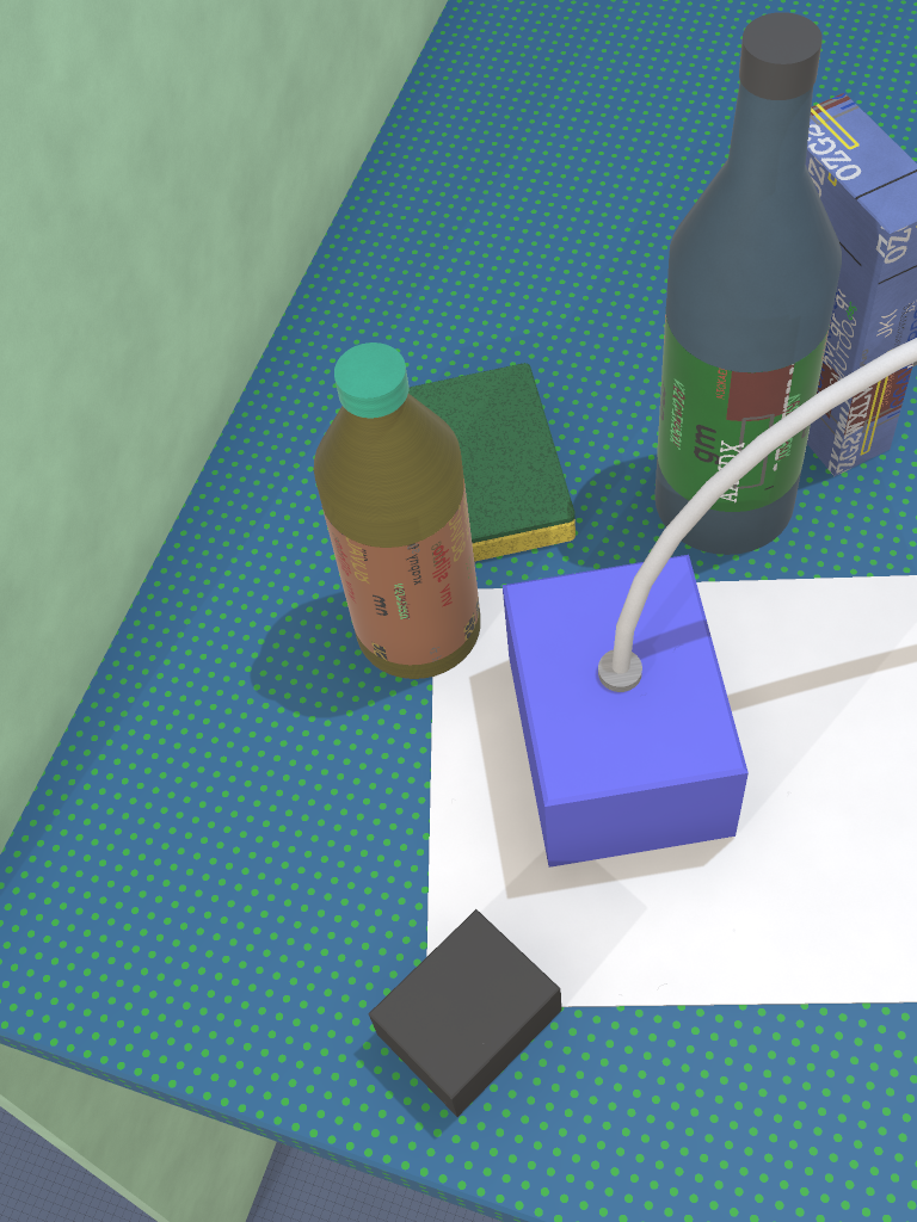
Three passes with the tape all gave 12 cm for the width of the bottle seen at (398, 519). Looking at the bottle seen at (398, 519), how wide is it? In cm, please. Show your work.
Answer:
True span = 12.0 cm (given)
So the width is 12.0 cm.
